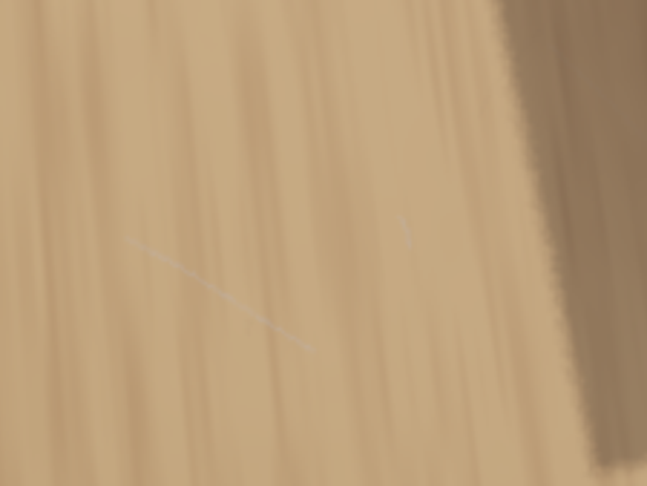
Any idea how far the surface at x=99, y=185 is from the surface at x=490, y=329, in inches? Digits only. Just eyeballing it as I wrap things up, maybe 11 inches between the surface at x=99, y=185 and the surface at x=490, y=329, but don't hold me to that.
3

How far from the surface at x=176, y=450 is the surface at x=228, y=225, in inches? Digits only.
1.6

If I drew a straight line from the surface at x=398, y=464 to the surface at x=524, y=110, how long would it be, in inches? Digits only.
2.8

